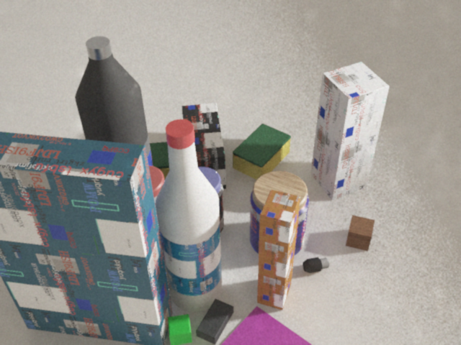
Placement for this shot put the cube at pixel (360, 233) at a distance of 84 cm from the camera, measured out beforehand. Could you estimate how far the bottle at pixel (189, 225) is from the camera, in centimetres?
65.7 cm.
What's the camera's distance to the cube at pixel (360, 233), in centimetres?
84 cm.
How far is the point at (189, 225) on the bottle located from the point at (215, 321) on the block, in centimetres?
17.5 cm.
